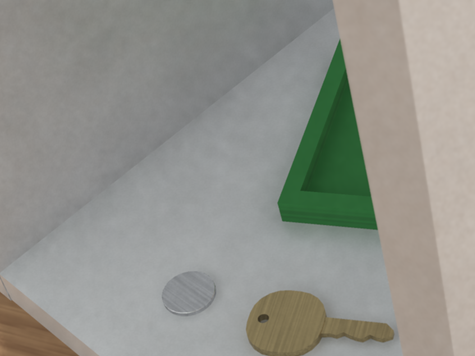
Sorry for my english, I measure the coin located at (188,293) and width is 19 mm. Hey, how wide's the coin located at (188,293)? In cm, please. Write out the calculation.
True size = 1.9 cm, as given
So the width is 1.9 cm.
